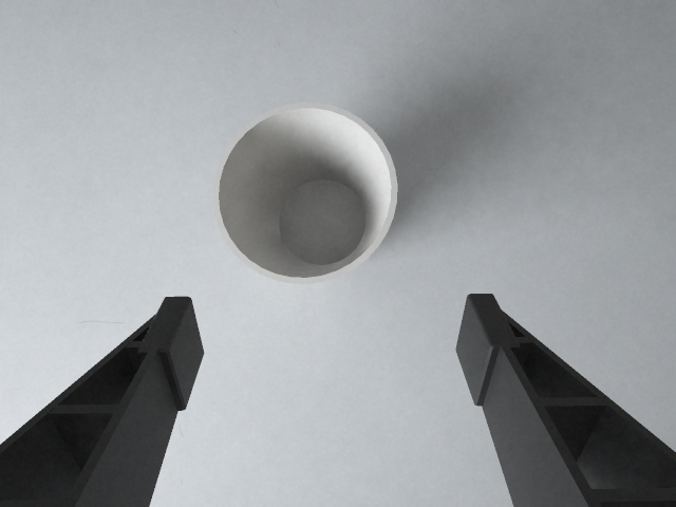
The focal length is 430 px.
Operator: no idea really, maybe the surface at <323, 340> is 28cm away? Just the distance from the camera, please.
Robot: Around 26.9cm.
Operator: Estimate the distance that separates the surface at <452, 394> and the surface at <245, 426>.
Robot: Around 13cm.
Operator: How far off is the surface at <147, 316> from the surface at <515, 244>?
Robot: Around 24.3cm.
